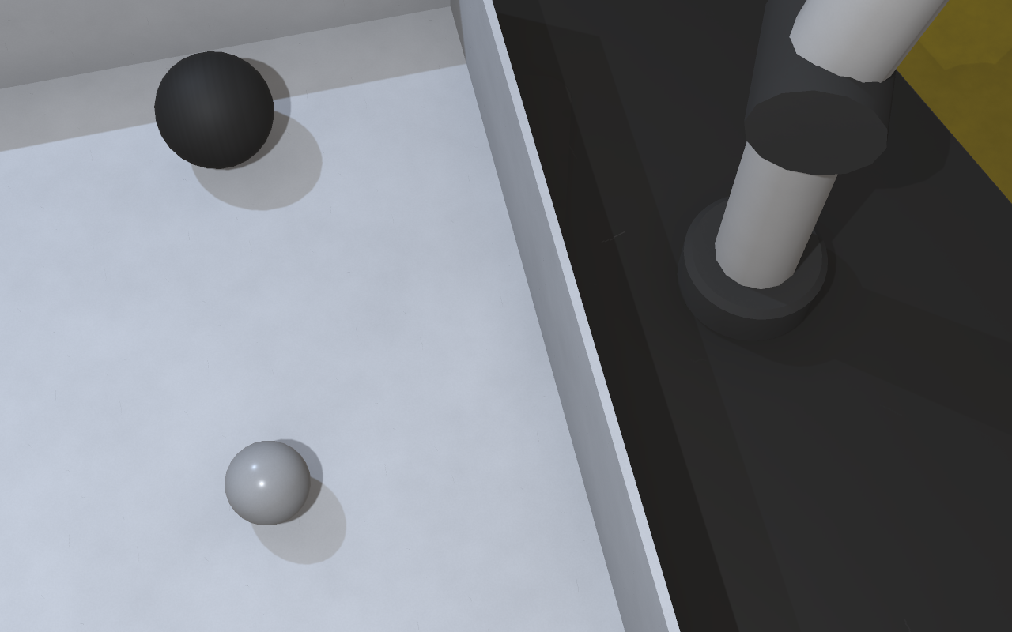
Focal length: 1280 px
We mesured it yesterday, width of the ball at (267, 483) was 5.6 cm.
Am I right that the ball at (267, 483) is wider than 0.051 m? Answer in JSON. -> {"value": true}
